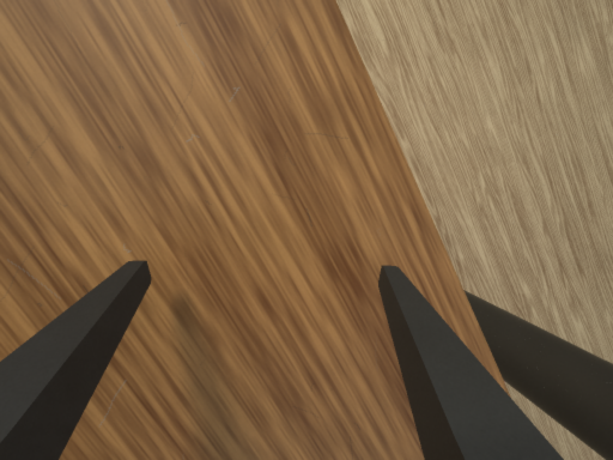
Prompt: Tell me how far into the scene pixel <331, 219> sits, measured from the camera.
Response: The camera is separated from pixel <331, 219> by 13.6 cm.

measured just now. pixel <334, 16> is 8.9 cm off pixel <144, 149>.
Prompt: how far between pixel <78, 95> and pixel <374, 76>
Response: The 3D distance between pixel <78, 95> and pixel <374, 76> comes to 82.7 cm.

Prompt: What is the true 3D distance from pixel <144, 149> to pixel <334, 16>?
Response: The vector from pixel <144, 149> to pixel <334, 16> has a length of 8.9 cm.

